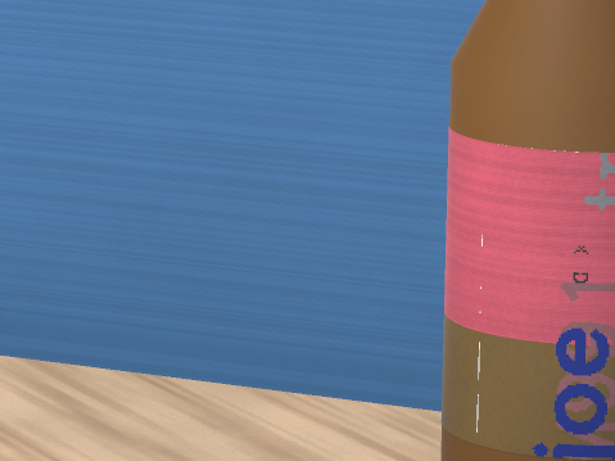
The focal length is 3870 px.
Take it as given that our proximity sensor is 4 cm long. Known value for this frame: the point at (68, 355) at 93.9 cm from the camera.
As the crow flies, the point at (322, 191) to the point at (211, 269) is 3.6 cm.
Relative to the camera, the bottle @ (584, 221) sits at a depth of 78.4 cm.
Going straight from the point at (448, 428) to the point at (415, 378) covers 8.9 cm.
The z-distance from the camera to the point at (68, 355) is 93.9 cm.
